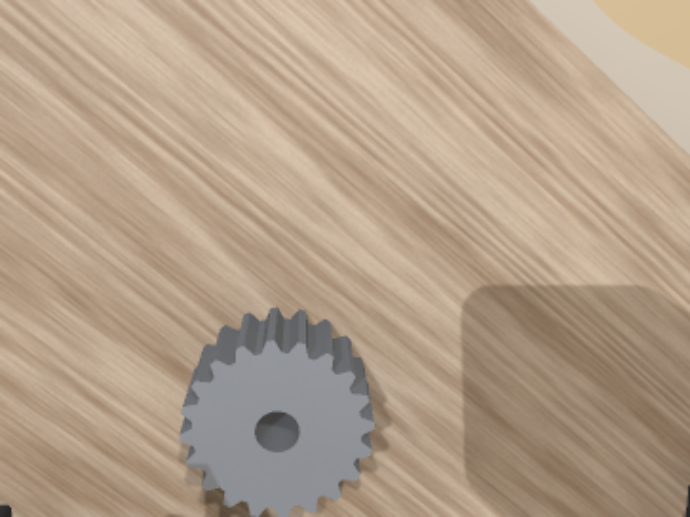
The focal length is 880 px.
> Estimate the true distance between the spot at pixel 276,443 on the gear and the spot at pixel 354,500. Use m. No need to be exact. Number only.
0.03
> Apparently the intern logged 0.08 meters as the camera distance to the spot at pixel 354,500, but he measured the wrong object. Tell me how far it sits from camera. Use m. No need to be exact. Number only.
0.19
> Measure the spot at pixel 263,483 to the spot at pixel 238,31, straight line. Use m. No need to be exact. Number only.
0.09
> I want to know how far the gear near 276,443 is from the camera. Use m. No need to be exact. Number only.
0.17
